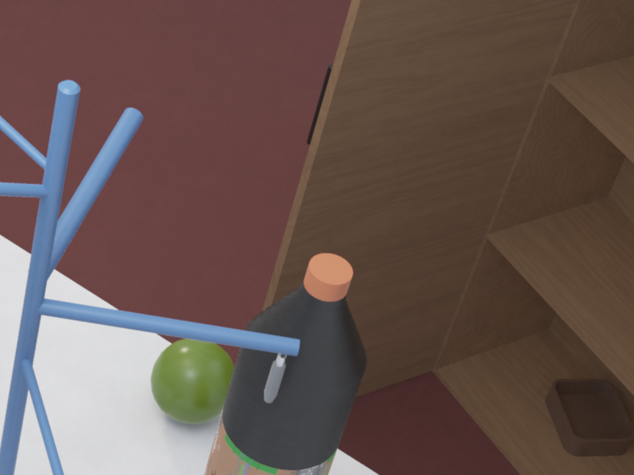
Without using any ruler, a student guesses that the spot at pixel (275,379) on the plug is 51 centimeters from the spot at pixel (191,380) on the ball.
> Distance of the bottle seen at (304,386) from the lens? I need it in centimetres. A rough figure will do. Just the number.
118
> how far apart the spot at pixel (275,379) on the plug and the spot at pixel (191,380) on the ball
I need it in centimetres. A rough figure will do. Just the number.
26
